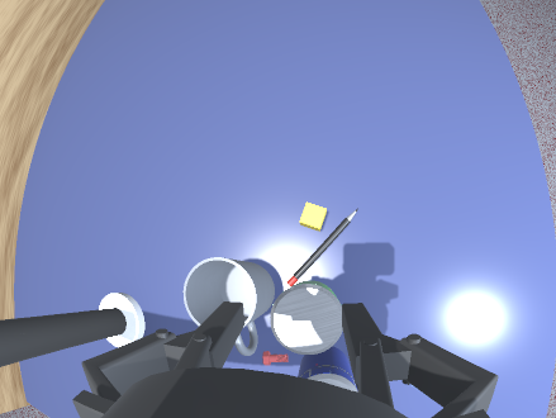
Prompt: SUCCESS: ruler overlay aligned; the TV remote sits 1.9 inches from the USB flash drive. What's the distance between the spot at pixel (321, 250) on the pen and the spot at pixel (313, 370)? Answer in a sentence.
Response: The vector from the spot at pixel (321, 250) on the pen to the spot at pixel (313, 370) has a length of 6.4 inches.

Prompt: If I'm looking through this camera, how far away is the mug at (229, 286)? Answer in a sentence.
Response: The distance between the lens and the mug at (229, 286) is 15.2 inches.

